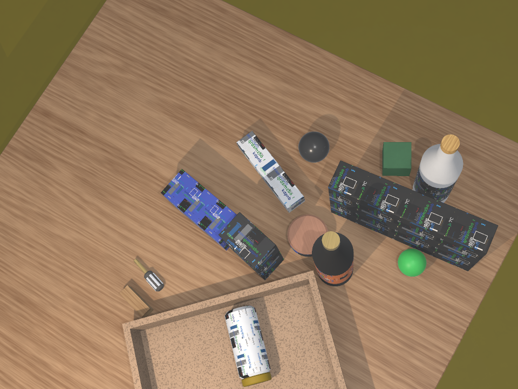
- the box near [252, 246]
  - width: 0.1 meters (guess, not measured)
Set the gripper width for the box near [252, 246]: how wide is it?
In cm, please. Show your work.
Distance from the camera ≈ 130.2 cm
Edges: (240, 258), (263, 233)
Size in pixels = √((263 - 240)² + (258 - 233)²) = 34 px
Focal length ≈ 690 px
Real size = distance from the camera × size in pixels / focal length = 130.2 × 34 / 690 = 6.4 cm
